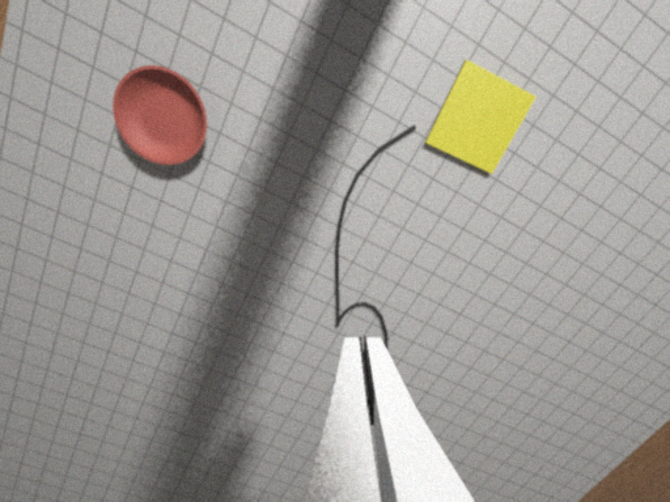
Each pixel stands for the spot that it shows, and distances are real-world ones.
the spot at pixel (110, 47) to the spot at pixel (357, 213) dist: 29.3 cm
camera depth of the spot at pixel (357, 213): 36.5 cm
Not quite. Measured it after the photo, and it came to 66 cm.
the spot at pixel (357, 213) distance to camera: 66 cm
